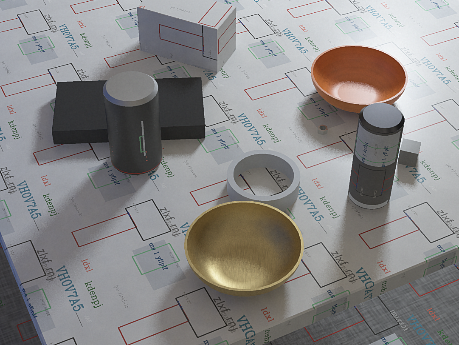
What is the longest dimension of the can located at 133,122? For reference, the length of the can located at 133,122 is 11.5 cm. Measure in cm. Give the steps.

Real span = 11.5 cm (your figure)
Answer: 11.5 cm
